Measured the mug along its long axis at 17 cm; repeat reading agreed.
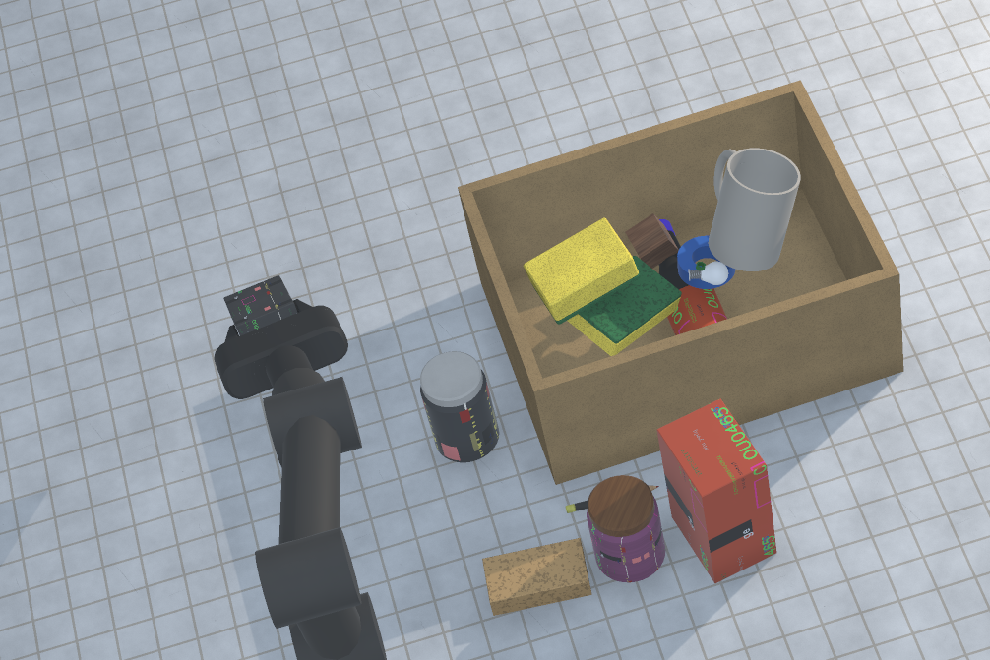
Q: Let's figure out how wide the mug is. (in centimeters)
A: 10 cm
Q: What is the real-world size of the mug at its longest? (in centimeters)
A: 17 cm
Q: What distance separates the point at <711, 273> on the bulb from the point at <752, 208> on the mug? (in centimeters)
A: 12 cm
